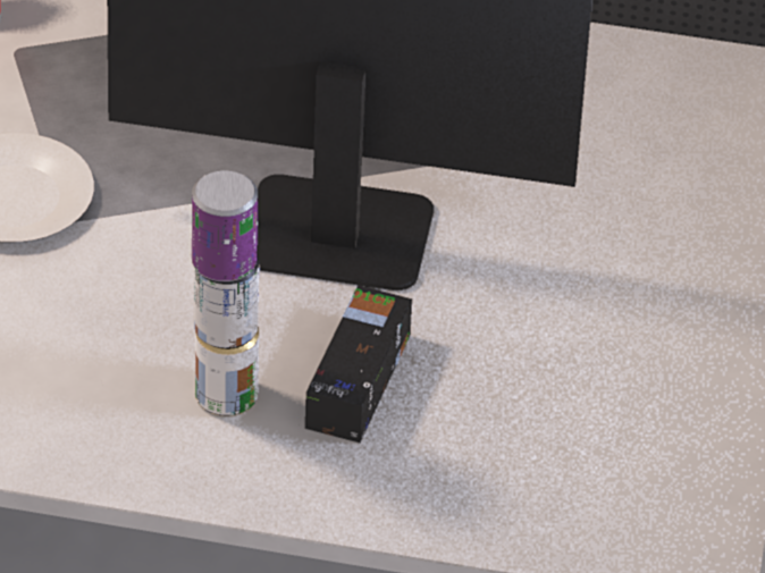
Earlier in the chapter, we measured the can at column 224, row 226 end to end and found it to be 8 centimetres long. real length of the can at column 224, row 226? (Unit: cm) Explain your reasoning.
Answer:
True span = 8.0 cm (your figure)
So the length is 8.0 cm.
